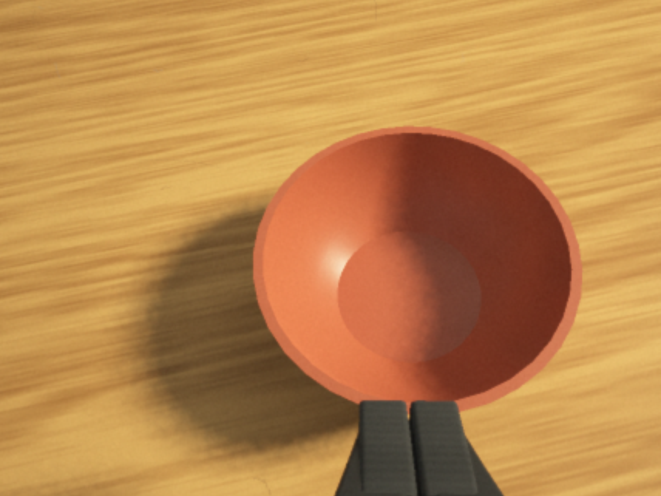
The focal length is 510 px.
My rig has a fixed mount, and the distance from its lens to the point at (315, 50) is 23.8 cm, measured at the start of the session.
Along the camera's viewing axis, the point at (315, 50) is 23.8 cm out.
